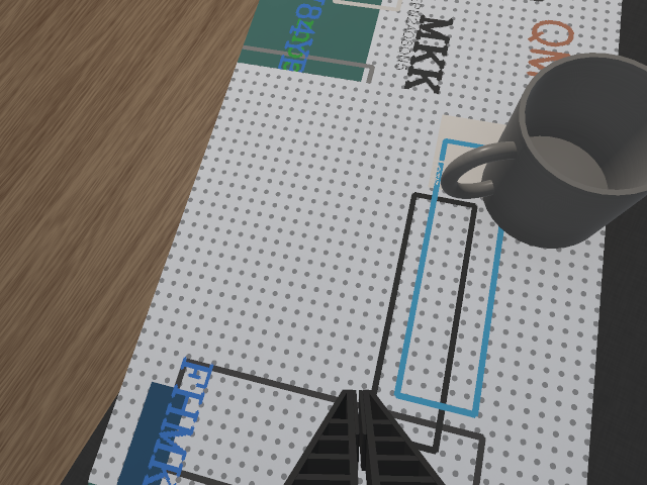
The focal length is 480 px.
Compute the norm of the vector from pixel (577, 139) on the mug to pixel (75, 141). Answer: about 142.5 cm
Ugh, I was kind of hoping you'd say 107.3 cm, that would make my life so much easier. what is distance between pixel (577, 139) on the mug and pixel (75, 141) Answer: about 142.5 cm
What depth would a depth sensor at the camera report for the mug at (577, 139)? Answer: about 33.3 cm
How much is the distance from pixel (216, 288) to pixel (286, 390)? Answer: about 8.3 cm
